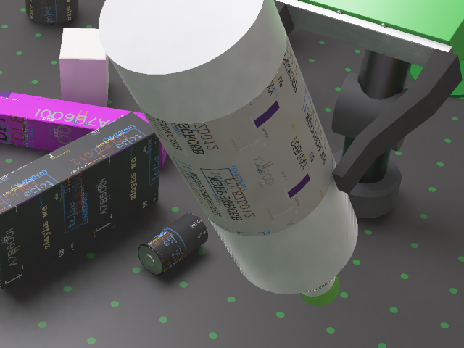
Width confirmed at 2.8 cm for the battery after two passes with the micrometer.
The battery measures 2.8 cm across.
